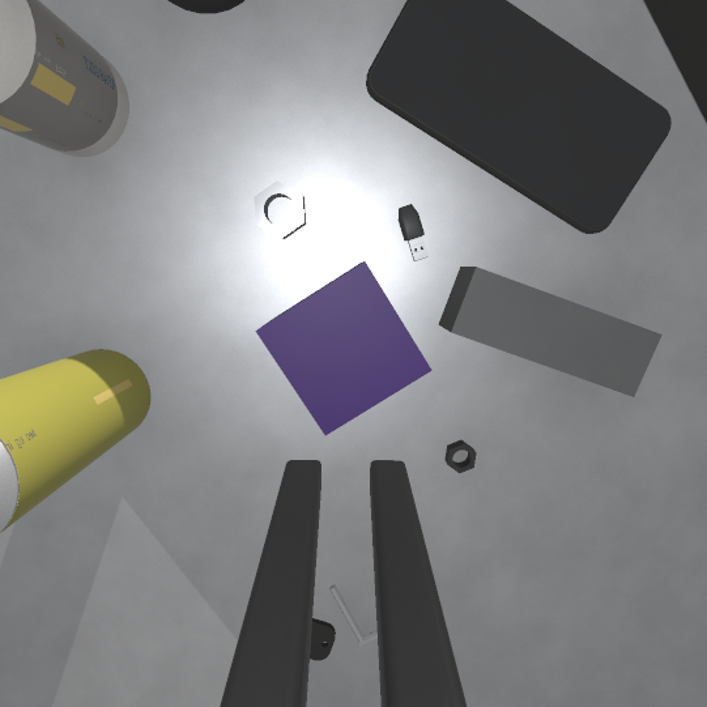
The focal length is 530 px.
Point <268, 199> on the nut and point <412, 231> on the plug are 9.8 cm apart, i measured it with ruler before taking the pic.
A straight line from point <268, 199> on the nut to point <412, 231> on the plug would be 9.8 cm long.
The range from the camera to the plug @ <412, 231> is 35.5 cm.
